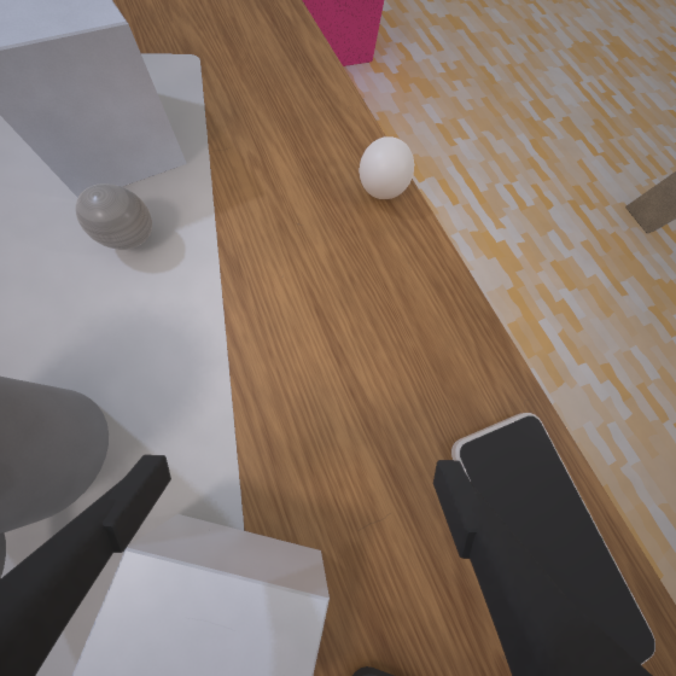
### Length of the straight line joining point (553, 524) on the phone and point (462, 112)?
154.1 centimetres

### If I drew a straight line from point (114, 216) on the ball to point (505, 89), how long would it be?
177.2 centimetres

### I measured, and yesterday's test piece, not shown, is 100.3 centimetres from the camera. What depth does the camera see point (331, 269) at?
22.4 centimetres

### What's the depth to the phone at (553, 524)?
17.9 centimetres

